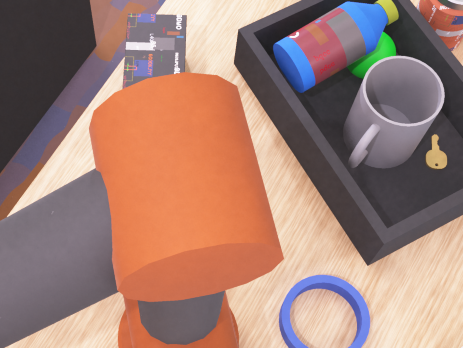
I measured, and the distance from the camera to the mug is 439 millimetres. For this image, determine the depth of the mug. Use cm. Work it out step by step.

Depth ≈ 43.9 cm (given)
There's nothing to calculate: the depth is 43.9 cm.
